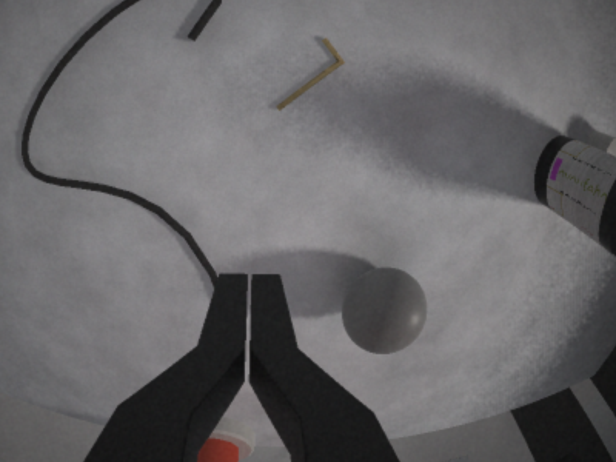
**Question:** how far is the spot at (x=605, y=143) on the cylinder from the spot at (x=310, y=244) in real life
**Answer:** approx 257 millimeters

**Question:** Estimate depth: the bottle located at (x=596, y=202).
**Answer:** The camera is 153 millimeters from the bottle located at (x=596, y=202).

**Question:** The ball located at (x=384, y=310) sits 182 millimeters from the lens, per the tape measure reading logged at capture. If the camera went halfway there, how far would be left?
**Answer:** That would be 91 millimeters.

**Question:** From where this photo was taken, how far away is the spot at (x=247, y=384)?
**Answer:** 273 millimeters from the camera.

